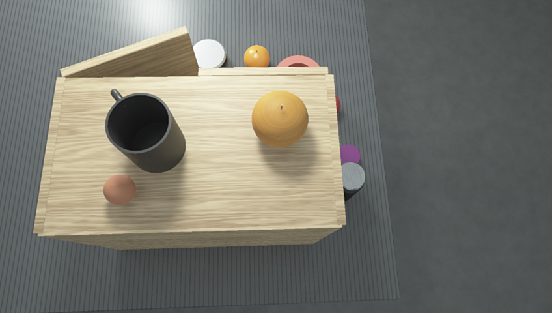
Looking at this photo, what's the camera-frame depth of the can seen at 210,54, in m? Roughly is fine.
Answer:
Looks like 0.89 m.
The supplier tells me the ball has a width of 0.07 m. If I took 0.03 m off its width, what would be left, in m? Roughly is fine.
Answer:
That comes to 0.04 m.
